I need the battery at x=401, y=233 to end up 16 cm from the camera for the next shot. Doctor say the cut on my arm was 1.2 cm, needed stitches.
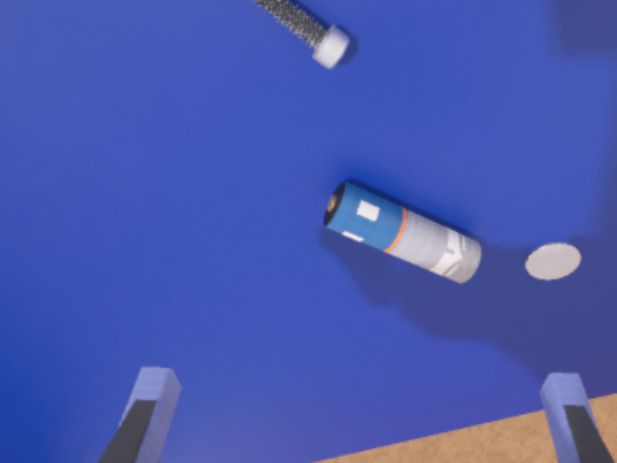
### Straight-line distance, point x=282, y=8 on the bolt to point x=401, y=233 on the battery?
9.6 cm

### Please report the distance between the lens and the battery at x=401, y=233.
19.8 cm

